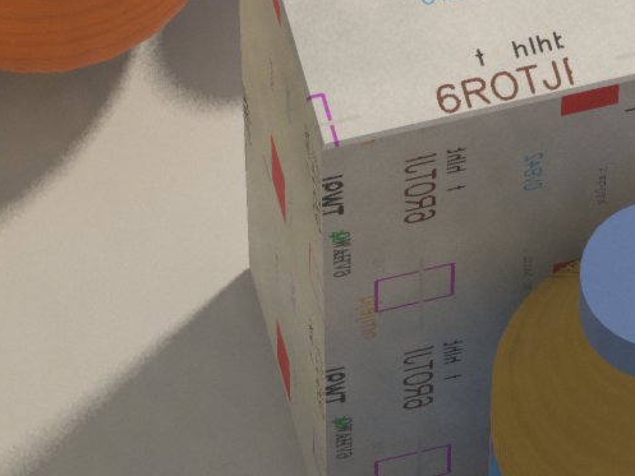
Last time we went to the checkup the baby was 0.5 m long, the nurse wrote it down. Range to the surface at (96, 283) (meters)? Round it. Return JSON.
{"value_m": 1.4}
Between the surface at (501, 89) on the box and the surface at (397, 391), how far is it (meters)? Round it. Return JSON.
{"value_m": 0.1}
